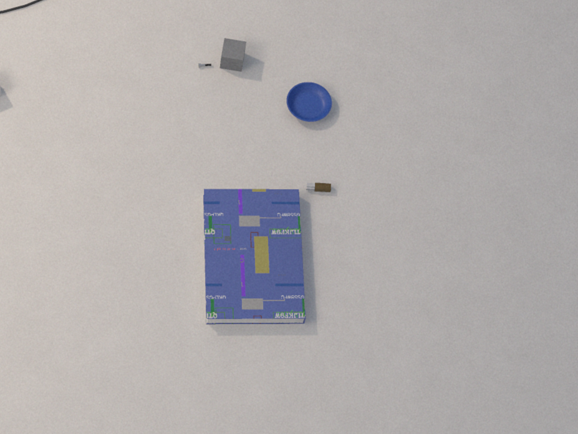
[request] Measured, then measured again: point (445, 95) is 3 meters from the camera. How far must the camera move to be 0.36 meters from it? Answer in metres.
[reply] 2.64 meters
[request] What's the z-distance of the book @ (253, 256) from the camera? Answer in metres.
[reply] 2.79 meters
